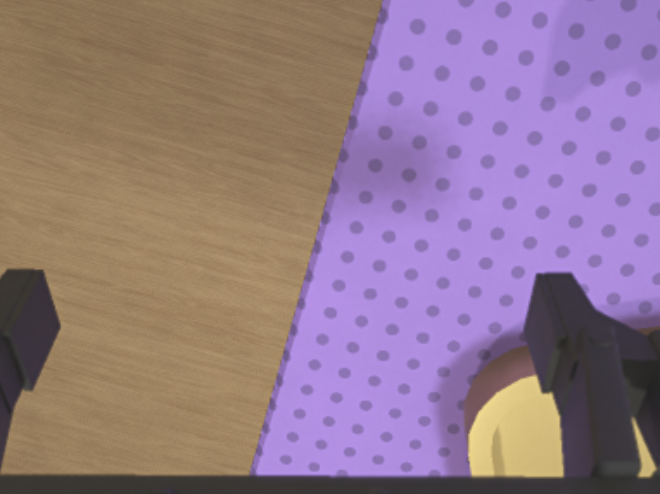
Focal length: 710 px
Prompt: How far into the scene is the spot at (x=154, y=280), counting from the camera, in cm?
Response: Seen from the camera, the spot at (x=154, y=280) lies at a depth of 126.9 centimetres.

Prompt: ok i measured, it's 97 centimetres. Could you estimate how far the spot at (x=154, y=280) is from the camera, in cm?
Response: The depth at the spot at (x=154, y=280) is 97 centimetres.

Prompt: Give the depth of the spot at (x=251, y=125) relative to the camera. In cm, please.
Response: Measured from the camera, the spot at (x=251, y=125) is 86.8 centimetres away.

